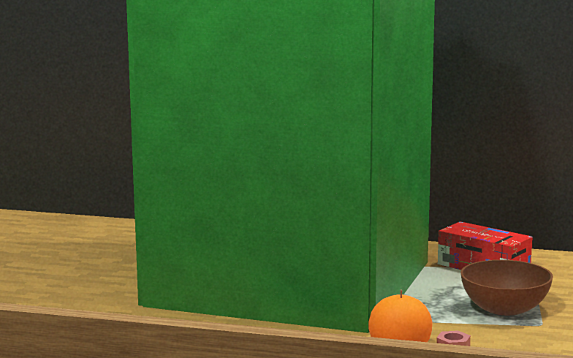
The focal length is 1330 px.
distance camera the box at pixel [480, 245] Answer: about 1.97 m
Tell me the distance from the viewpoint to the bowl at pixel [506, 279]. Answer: about 1.89 m
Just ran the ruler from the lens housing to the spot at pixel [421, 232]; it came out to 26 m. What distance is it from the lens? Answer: I think there's been a mix-up: it looks like 1.98 m, not 26 m.
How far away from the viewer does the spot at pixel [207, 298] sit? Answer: about 1.82 m
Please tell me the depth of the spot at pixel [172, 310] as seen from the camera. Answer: about 1.85 m
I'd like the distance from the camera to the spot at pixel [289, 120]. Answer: about 1.72 m
